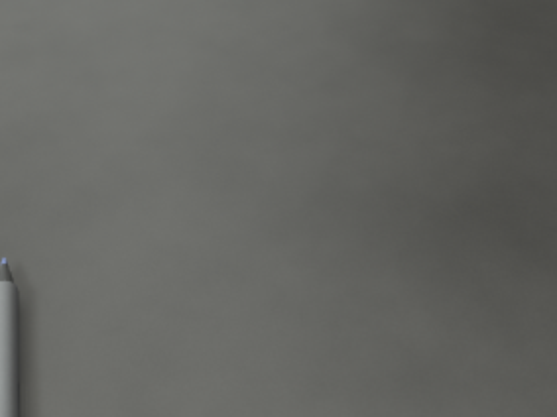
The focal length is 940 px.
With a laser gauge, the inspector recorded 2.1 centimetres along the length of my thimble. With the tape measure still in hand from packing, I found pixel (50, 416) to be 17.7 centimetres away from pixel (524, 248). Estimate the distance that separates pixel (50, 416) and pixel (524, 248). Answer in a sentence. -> I get 17.7 centimetres.
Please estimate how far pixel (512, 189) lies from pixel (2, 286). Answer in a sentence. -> It comes to 19.6 centimetres.
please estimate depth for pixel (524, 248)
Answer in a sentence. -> The depth is 34.6 centimetres.
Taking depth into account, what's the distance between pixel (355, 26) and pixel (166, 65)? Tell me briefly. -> Straight line: 9.7 centimetres.
